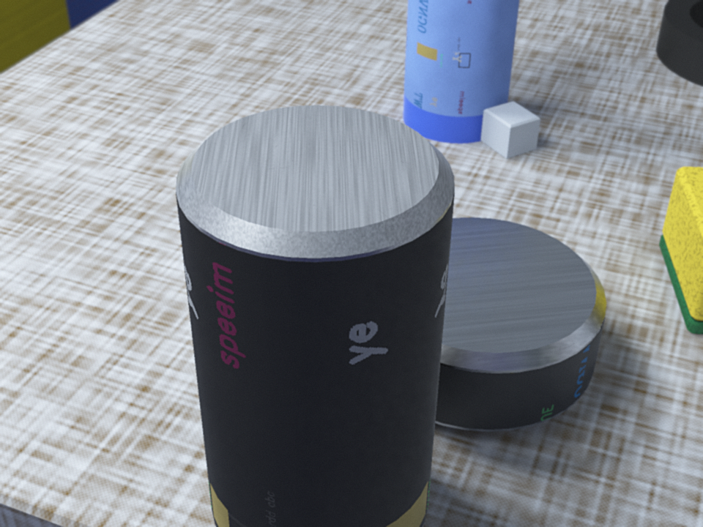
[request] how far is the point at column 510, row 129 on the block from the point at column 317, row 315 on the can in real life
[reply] 10.7 inches
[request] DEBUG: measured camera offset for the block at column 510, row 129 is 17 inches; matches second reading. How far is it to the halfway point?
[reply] 8.5 inches
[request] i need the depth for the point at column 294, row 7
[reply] 22.9 inches
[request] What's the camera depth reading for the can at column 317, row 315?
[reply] 7.9 inches
